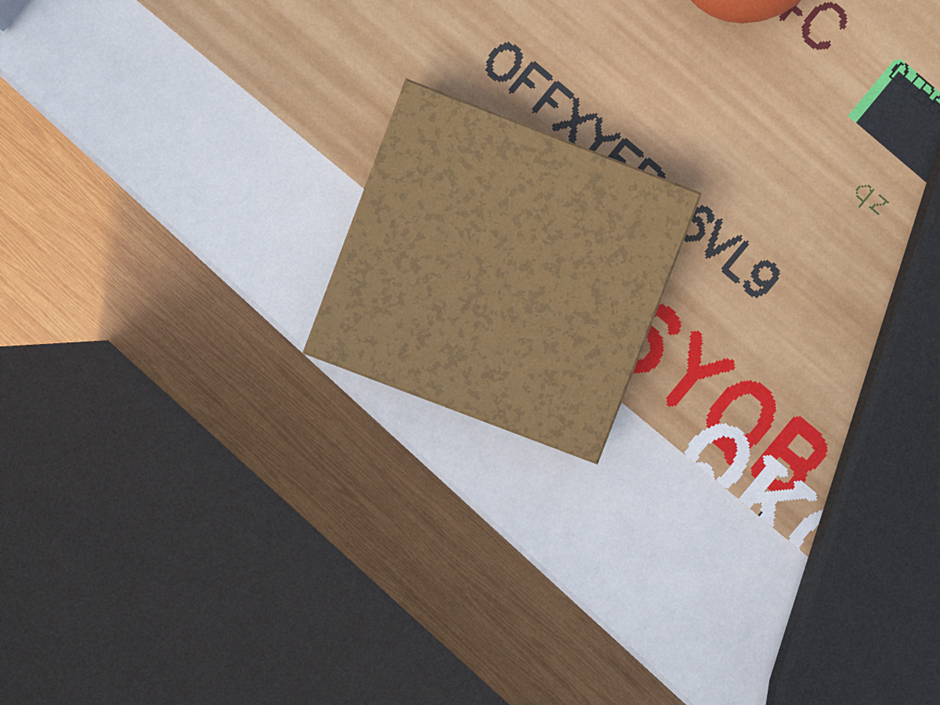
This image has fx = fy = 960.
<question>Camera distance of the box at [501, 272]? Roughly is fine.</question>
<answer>About 26 cm.</answer>
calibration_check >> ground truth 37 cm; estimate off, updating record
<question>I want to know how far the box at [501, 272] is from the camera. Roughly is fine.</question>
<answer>37 cm.</answer>
